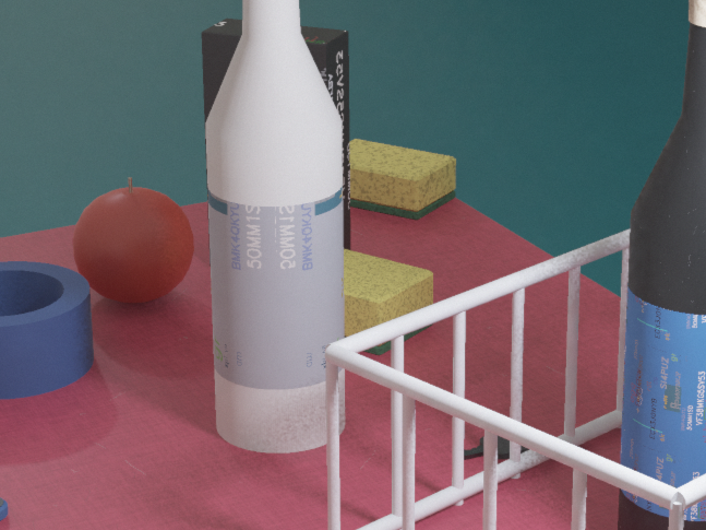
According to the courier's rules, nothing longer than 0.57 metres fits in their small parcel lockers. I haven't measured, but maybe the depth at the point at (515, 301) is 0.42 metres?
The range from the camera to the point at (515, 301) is 1.14 metres.
